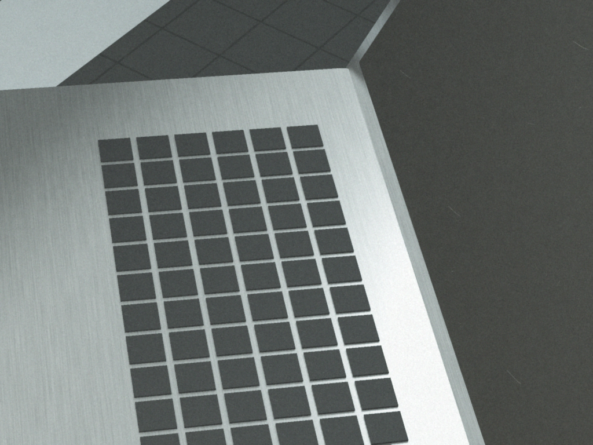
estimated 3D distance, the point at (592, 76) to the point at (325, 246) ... 6.3 in
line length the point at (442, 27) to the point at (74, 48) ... 8.4 in
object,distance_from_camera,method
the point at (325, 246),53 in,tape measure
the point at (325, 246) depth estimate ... 53 in
